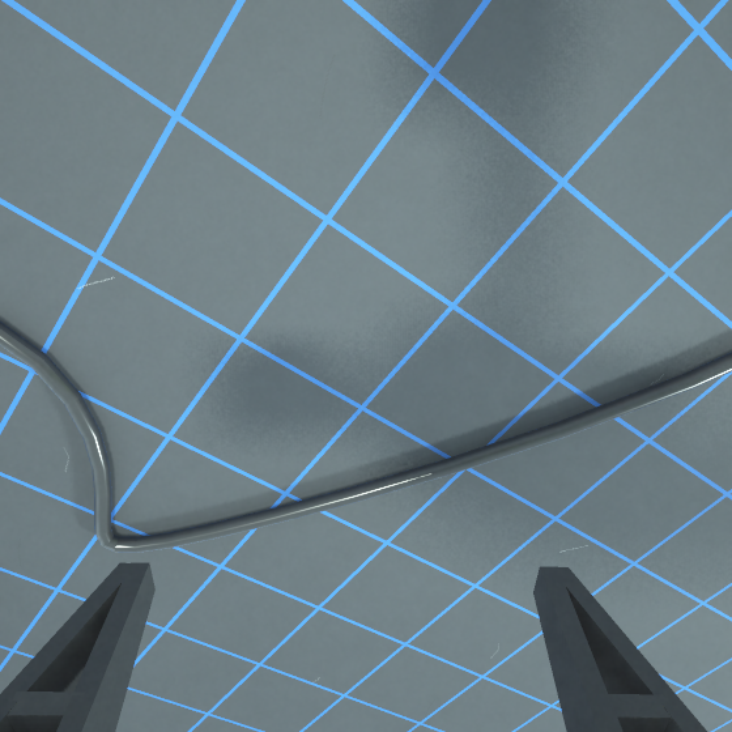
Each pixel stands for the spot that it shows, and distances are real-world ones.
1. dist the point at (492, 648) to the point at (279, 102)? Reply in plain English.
Measured in 3D, the distance from the point at (492, 648) to the point at (279, 102) is 240 mm.
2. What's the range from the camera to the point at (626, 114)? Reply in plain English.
Relative to the camera, the point at (626, 114) sits at a depth of 164 mm.
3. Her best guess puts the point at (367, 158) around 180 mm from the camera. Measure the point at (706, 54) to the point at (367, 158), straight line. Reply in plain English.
Straight-line distance, the point at (706, 54) to the point at (367, 158): 87 mm.
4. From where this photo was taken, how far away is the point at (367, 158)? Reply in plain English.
The depth at the point at (367, 158) is 166 mm.
